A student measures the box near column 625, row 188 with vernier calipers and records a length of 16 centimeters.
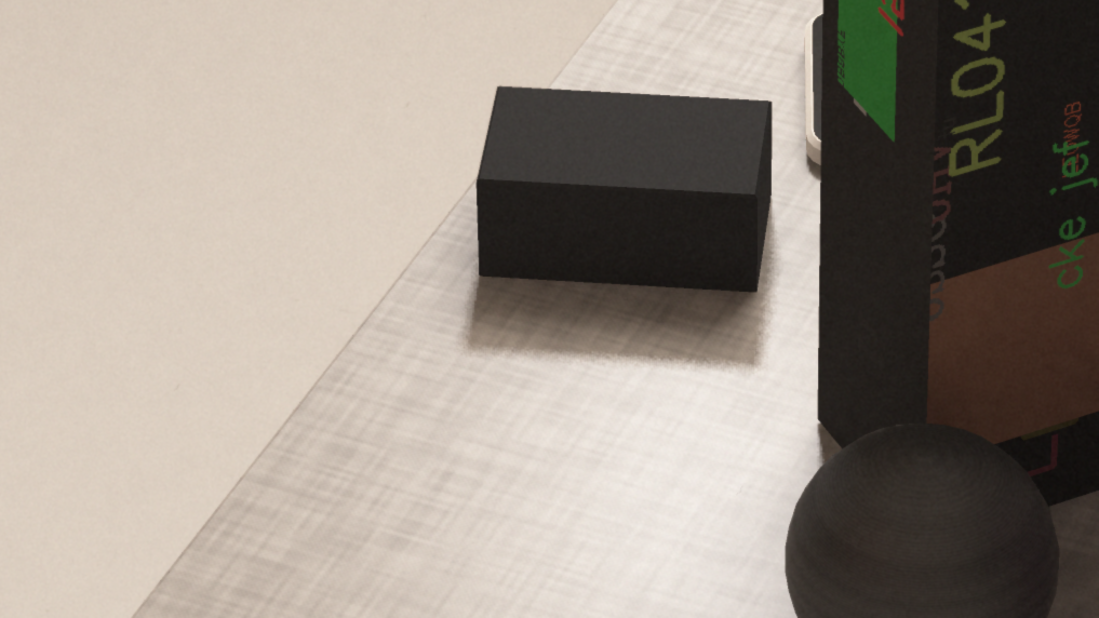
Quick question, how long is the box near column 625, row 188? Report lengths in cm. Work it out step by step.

Real span ~ 16.0 cm (your figure)
Answer: 16.0 cm
